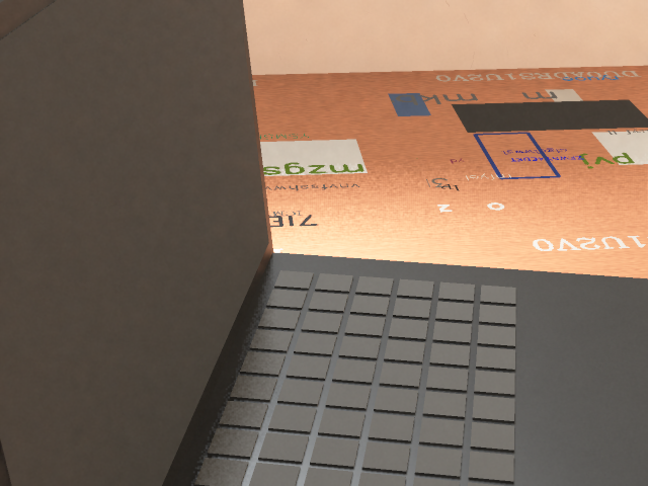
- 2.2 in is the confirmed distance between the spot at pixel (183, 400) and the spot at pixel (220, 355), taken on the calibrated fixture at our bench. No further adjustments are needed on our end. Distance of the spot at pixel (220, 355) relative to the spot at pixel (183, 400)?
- 2.2 in
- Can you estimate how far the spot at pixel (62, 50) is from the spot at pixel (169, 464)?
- Around 6.3 in
